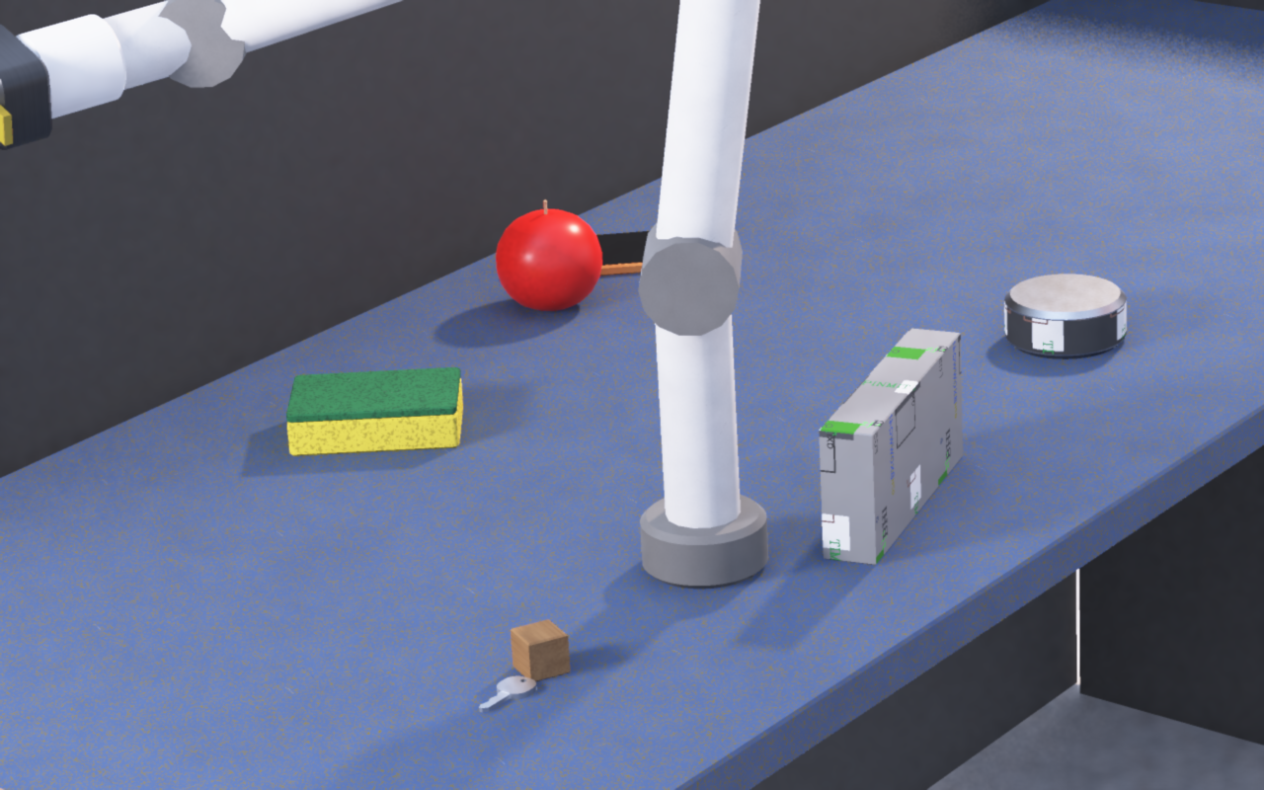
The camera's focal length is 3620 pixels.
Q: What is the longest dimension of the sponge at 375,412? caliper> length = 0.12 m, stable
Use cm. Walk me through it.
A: Physical size = 12.0 cm (your figure)
There's nothing to calculate: the length is 12.0 cm.
